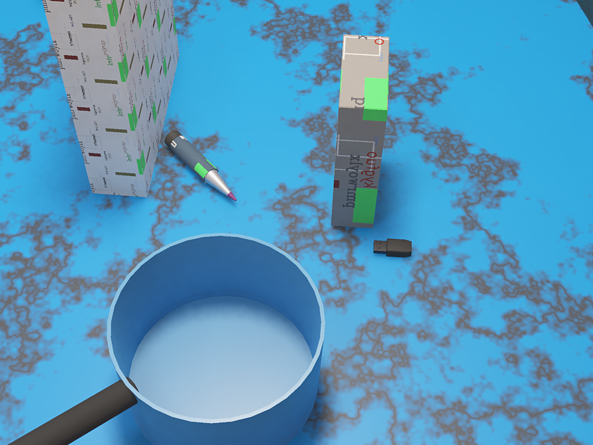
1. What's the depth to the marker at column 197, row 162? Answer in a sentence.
It's about 952 millimeters away.
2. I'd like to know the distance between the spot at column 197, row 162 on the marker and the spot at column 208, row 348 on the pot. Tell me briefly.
Close to 200 millimeters.
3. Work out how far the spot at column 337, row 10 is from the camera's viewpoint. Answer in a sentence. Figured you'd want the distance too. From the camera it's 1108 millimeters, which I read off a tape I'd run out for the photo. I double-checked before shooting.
It's 1108 millimeters.
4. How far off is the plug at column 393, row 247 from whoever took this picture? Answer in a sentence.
The depth is 904 millimeters.
